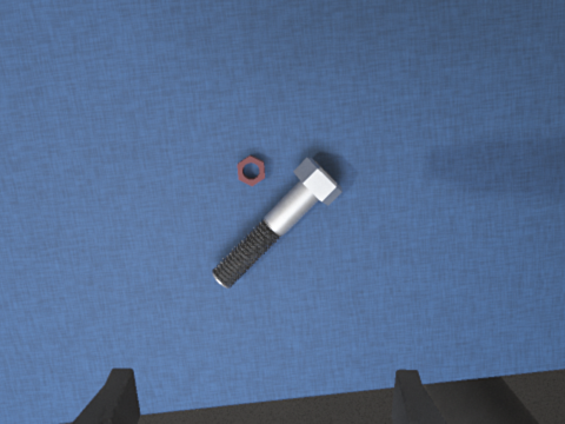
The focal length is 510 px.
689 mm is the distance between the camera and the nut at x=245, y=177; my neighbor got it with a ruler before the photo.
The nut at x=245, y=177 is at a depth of 689 mm.
